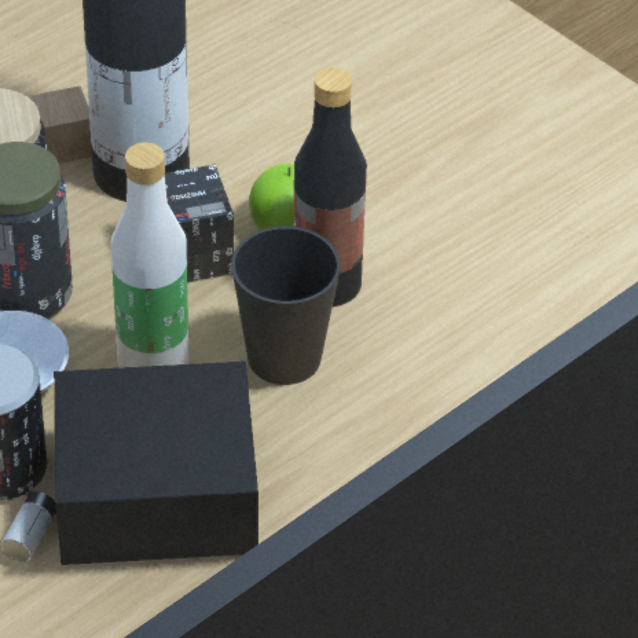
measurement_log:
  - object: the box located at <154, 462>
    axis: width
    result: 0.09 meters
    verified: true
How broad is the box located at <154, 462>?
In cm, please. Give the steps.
True size = 9.0 cm (from the question)
So the width is 9.0 cm.
